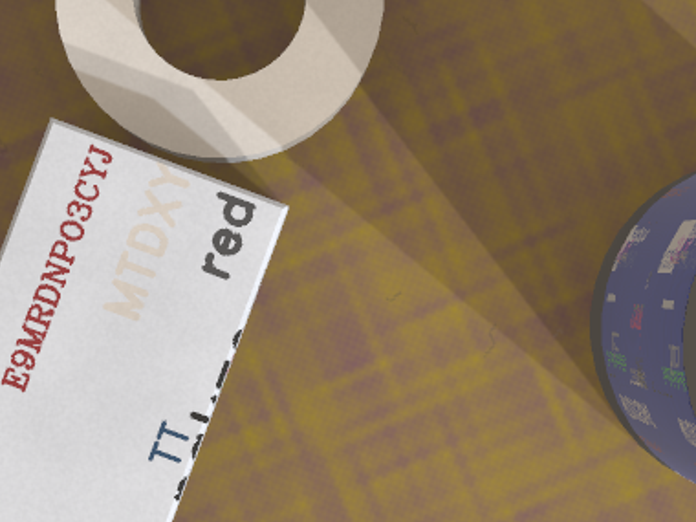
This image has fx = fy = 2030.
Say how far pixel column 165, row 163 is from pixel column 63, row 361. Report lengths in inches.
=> 1.5 inches
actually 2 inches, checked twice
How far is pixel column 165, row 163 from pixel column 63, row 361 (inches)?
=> 2 inches
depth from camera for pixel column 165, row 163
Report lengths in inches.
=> 18.2 inches
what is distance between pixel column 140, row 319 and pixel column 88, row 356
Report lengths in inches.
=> 0.6 inches
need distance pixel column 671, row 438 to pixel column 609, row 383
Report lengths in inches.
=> 2.4 inches
